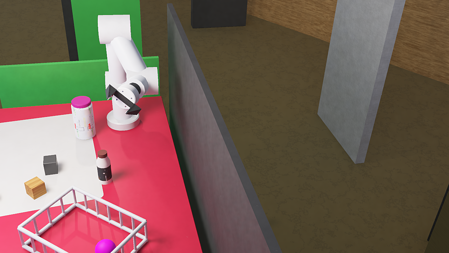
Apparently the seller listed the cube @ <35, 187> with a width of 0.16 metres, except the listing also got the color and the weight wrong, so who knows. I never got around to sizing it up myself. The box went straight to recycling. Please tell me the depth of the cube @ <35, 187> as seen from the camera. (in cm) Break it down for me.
Actual size ≈ 6.5 cm
Opposite edges: (26, 192), (44, 183)
Size in the image = √((44 − 26)² + (192 − 183)²) = 20 px
Focal length ≈ 480 px
Distance = focal length × actual size ÷ size in the image = 480 × 6.5 ÷ 20 = 156.0 cm
